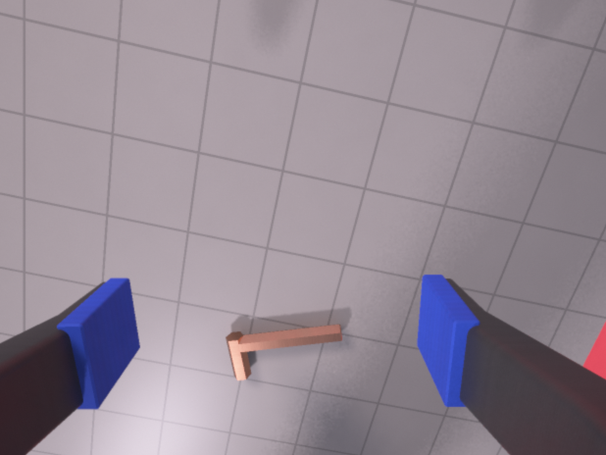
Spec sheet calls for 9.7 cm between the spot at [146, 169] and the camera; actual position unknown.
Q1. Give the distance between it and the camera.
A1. 18.2 cm

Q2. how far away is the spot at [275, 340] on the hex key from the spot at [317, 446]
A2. 8 cm

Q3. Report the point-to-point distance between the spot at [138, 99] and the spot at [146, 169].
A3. 3 cm

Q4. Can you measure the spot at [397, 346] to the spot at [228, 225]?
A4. 10.9 cm

